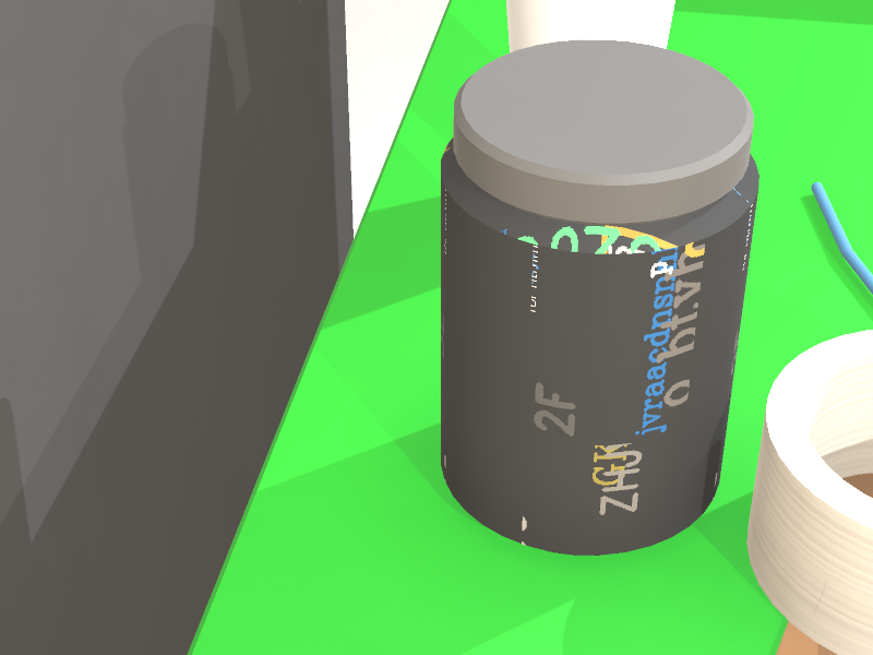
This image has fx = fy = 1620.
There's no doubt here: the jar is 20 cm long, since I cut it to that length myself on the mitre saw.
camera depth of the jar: 56 cm.
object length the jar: 20 cm.
